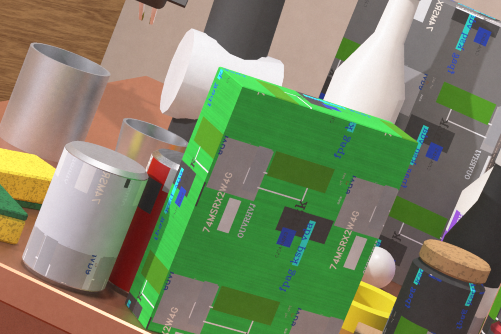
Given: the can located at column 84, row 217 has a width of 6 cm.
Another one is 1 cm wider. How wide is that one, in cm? 7 cm
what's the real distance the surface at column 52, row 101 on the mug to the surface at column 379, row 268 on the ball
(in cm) 30 cm
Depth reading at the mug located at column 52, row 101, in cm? 197 cm
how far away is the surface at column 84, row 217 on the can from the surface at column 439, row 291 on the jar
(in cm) 24 cm
